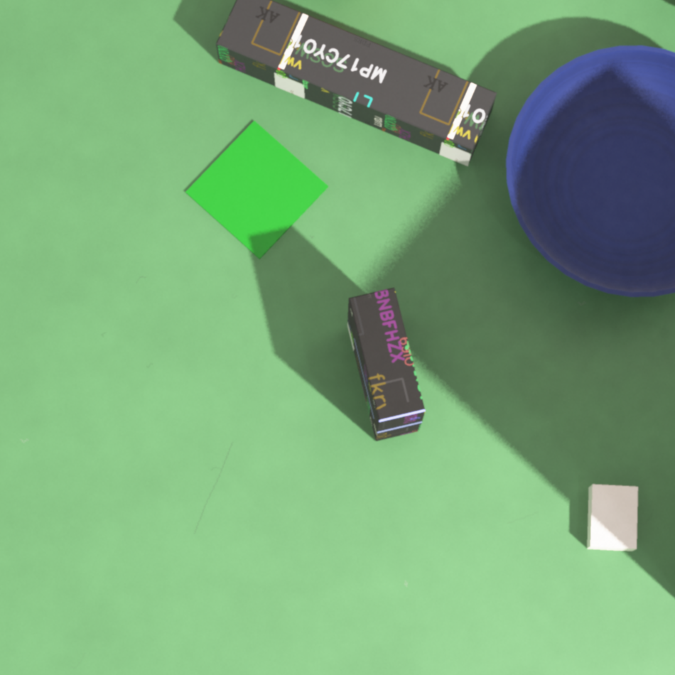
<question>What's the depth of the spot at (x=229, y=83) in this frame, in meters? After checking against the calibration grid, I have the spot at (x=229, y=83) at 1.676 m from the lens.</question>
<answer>1.676</answer>
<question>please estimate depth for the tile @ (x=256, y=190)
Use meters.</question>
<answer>1.655</answer>
